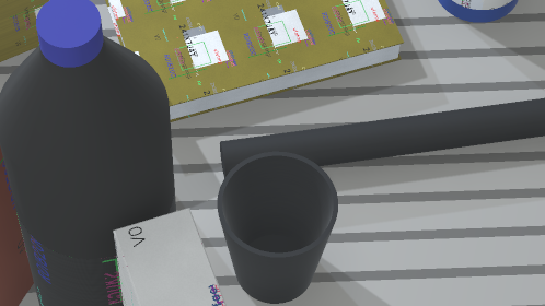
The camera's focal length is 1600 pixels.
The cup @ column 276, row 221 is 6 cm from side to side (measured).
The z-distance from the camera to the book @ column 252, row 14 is 97 cm.
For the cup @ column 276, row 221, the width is 6 cm.
